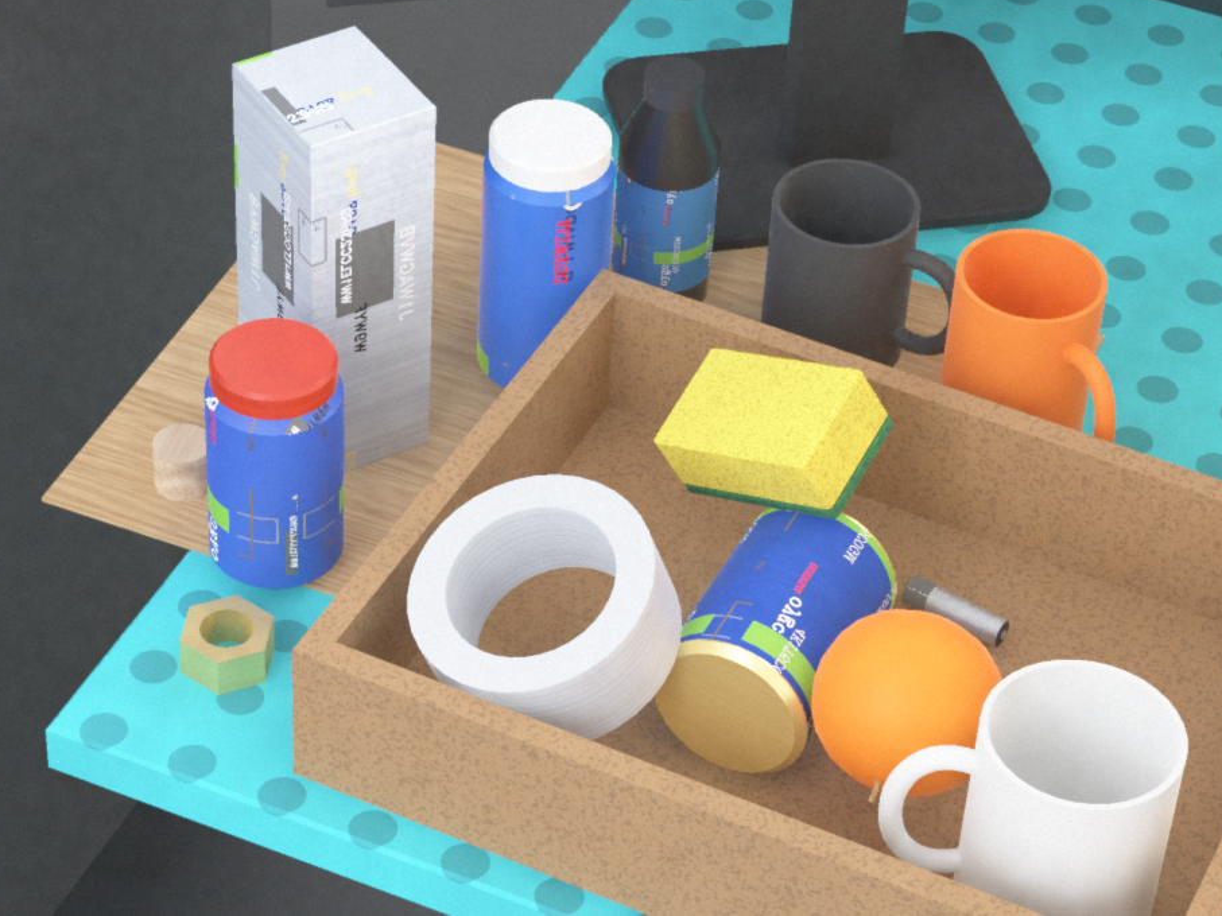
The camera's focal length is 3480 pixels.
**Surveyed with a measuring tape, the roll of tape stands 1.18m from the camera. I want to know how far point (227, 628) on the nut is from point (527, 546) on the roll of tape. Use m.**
It comes to 0.12m.

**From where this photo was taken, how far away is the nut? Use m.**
1.22m.

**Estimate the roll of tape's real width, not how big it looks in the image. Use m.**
0.09m

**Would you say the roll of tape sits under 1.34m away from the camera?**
Yes

